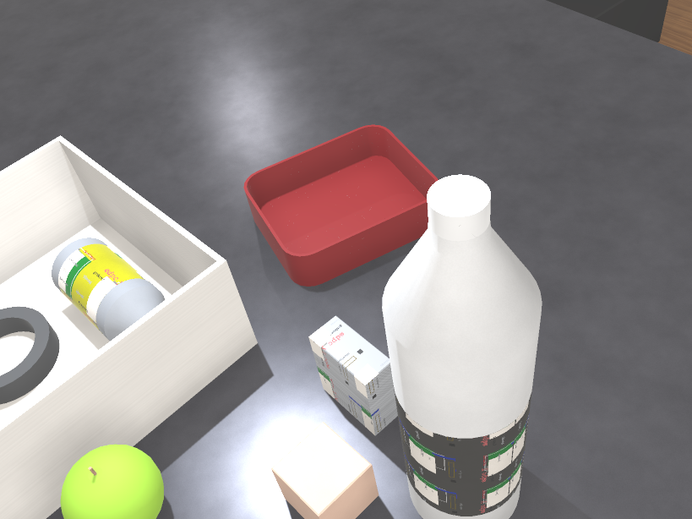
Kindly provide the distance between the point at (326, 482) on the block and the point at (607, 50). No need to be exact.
About 28 inches
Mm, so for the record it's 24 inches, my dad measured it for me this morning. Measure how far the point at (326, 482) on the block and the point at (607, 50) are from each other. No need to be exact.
24 inches
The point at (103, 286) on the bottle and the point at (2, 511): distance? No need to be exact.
About 7 inches
